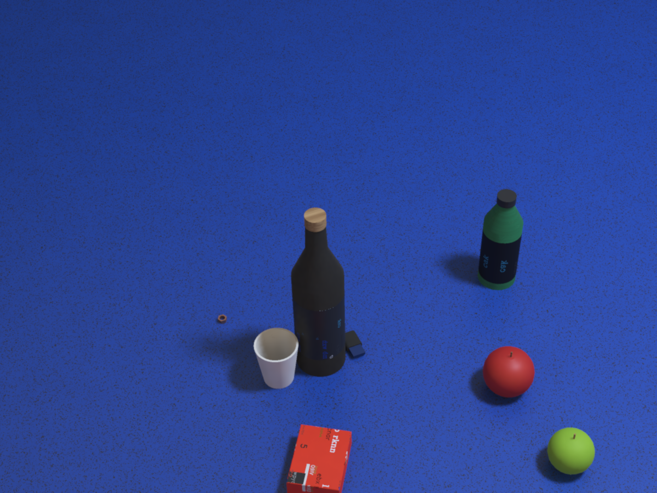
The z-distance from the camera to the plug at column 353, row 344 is 165cm.
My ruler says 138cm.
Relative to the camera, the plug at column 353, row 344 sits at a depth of 138cm.
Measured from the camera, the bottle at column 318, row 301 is 126cm away.
